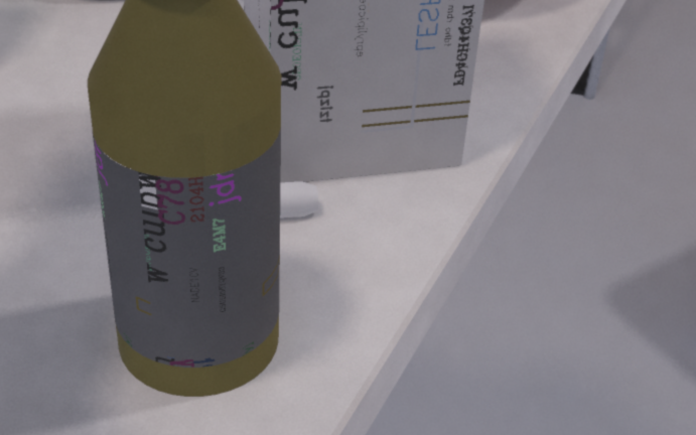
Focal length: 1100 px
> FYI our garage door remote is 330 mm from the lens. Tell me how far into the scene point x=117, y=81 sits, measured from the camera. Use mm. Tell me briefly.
Close to 317 mm.
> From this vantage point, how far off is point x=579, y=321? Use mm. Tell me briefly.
Point x=579, y=321 sits about 1658 mm away.
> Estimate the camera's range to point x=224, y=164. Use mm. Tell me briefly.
Around 326 mm.
